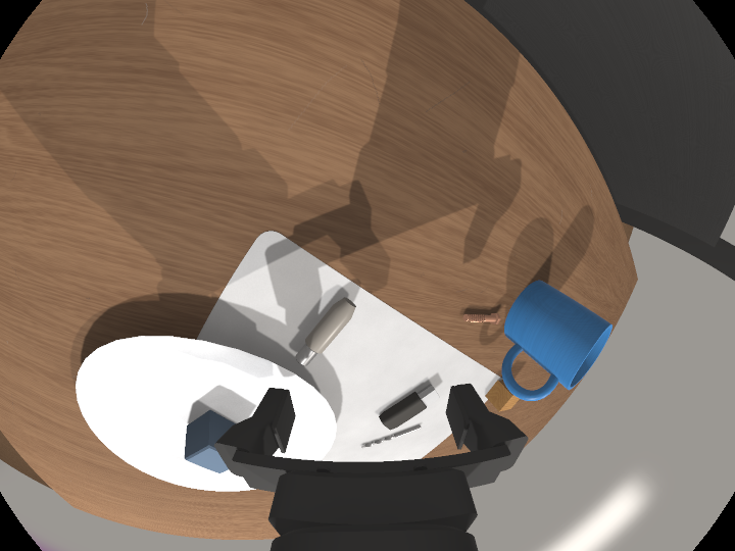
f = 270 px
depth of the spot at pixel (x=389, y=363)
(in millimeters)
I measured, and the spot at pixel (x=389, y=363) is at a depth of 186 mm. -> 186 mm
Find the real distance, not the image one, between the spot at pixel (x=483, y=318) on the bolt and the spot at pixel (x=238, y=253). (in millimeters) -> ~179 mm
